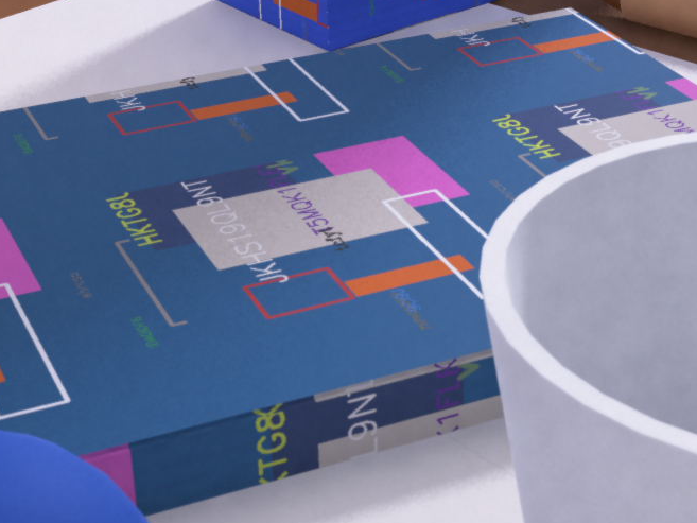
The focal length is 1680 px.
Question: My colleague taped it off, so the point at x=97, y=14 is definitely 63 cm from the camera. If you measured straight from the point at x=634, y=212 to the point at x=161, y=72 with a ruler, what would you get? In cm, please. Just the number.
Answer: 31.5

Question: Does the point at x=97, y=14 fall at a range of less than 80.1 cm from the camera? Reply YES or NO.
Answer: YES

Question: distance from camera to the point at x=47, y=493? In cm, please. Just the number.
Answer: 25.8

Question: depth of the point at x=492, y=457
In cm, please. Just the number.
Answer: 37.4

